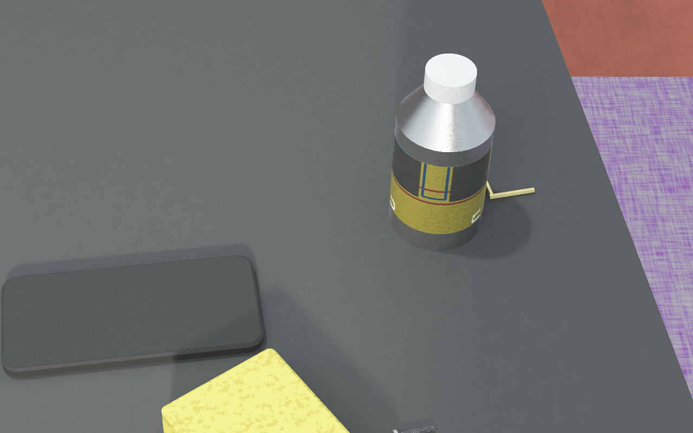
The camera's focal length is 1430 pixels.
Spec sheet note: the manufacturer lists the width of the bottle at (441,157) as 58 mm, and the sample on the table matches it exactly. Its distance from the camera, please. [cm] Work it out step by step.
True size = 5.8 cm, as given
Endpoints: (393, 145), (490, 158)
Size in the image = √((490 - 393)² + (158 - 145)²) = 98 px
Depth = focal length × true size / size in the image = 1430 × 5.8 / 98 = 84.6 cm
